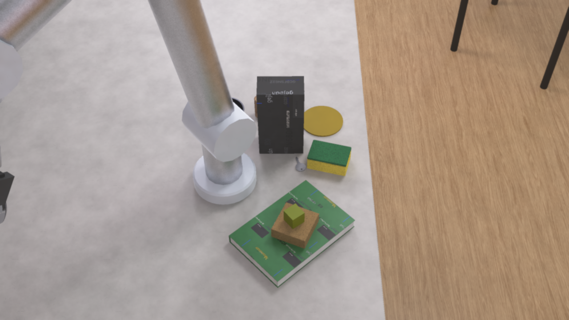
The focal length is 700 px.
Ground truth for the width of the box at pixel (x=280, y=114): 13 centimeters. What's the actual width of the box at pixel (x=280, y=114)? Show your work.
True size ~ 13.0 cm (given)
Answer: 13.0 cm
